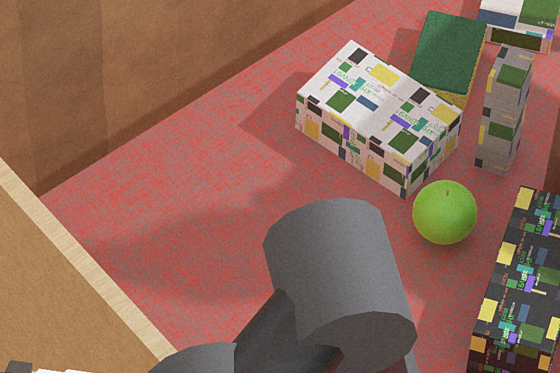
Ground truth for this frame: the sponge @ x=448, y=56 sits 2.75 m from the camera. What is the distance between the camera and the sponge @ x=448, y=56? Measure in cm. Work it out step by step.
Depth = 275.0 cm (your figure)
There's nothing to calculate: the depth is 275.0 cm.
